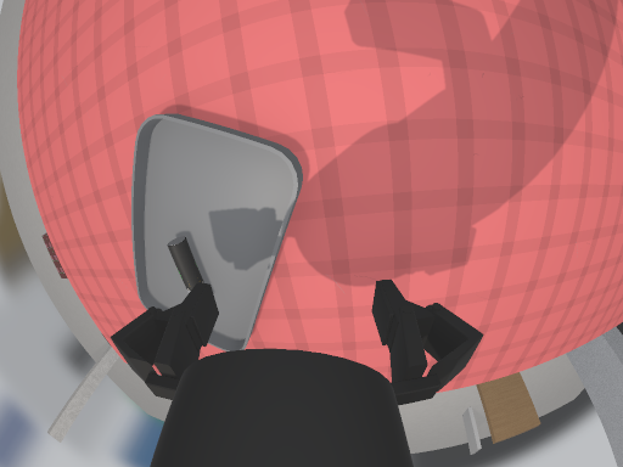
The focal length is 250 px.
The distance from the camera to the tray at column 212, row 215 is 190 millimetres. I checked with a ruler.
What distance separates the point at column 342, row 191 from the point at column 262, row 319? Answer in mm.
153 millimetres
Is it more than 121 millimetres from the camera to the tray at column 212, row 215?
yes
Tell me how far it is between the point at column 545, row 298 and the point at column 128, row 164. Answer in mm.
464 millimetres
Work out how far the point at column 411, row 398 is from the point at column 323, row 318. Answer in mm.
138 millimetres
